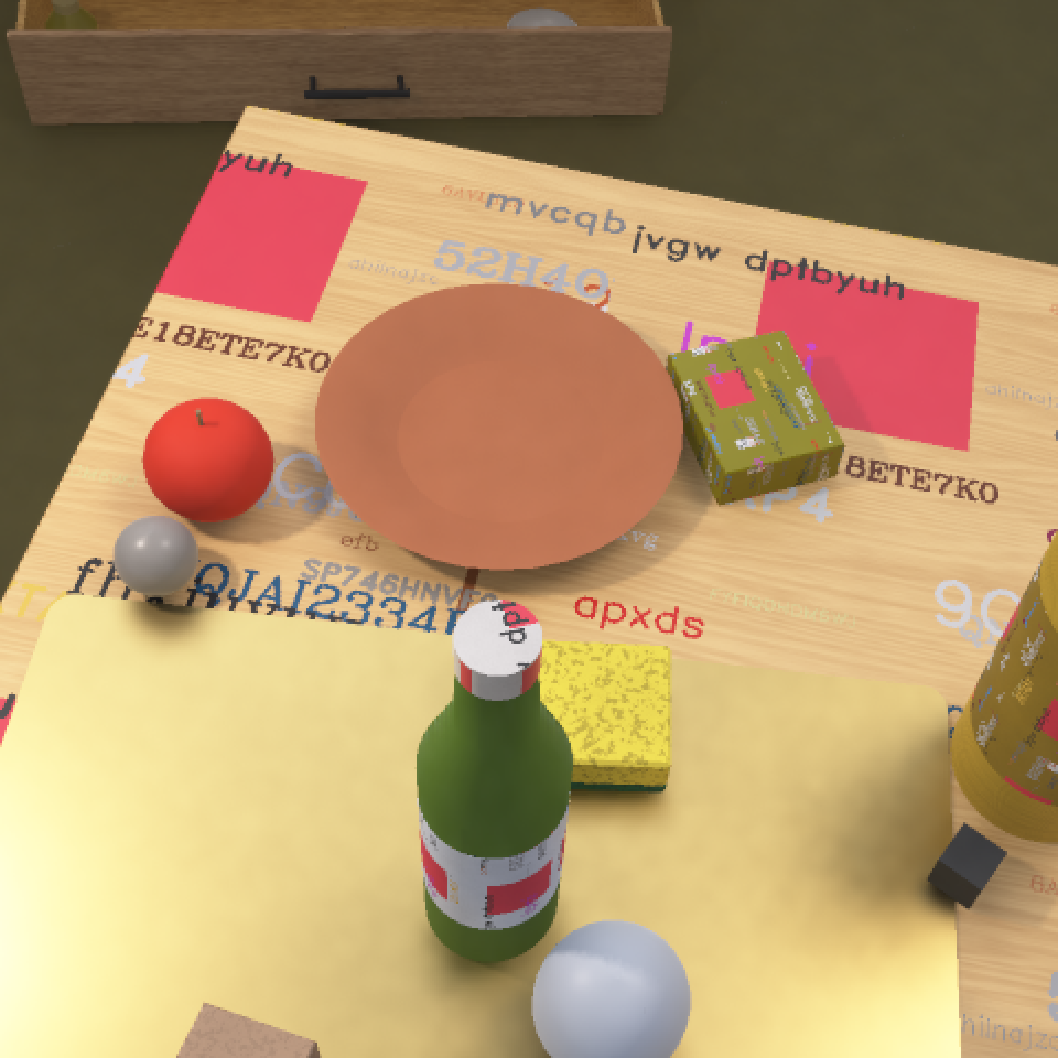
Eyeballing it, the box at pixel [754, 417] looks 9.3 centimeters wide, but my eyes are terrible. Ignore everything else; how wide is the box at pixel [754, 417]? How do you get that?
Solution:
Distance ≈ 87.3 cm
Edge pixels: (687, 434), (816, 397)
Apparent size = √((816 - 687)² + (434 - 397)²) = 134 px
Focal length ≈ 1590 px
Real size = distance × apparent size / focal length = 87.3 × 134 / 1590 = 7.4 cm
